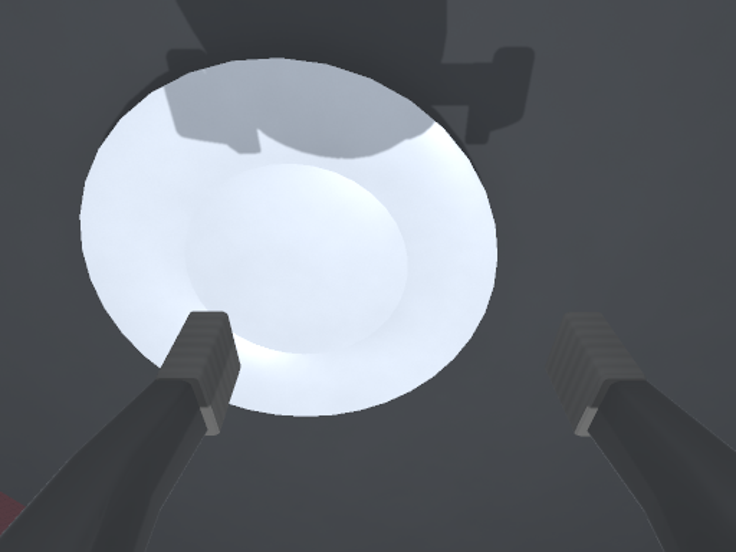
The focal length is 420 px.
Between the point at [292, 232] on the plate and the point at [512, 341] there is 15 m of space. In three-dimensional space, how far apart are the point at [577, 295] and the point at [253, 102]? Approx. 20.2 cm
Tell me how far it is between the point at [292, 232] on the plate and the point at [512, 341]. It looks closer to 15.2 cm, so I'd double-check that 15 m.
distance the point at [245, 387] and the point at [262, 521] Approx. 18.3 cm
